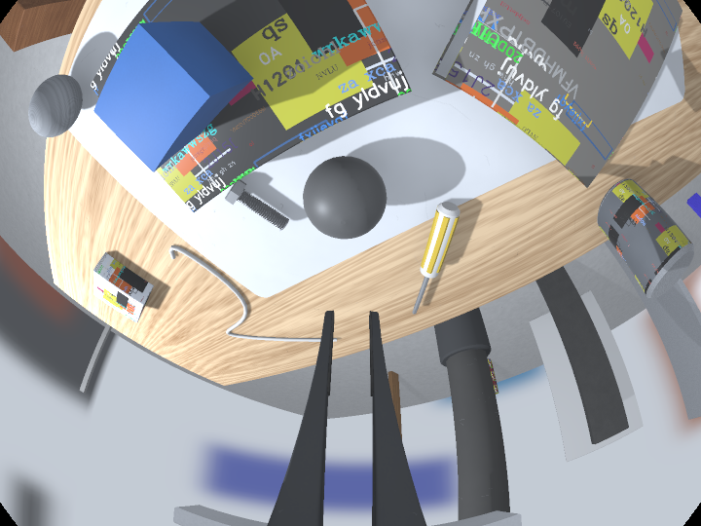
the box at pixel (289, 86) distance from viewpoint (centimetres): 10
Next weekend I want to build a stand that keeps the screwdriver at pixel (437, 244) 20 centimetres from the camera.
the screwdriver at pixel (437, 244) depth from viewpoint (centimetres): 21.5
